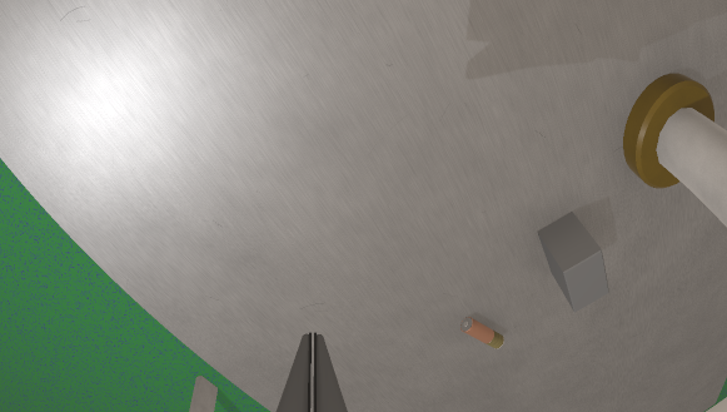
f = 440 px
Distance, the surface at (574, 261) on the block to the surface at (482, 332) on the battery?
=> Approximately 11.7 cm.
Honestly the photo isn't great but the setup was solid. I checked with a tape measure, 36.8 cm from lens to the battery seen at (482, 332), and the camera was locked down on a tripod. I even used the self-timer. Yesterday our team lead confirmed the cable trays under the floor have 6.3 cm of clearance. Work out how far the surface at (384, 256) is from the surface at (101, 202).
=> Approximately 21.2 cm.
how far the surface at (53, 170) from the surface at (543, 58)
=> Approximately 34.4 cm.
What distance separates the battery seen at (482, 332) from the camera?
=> 36.8 cm.
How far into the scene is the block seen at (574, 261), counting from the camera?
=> Approximately 28.7 cm.
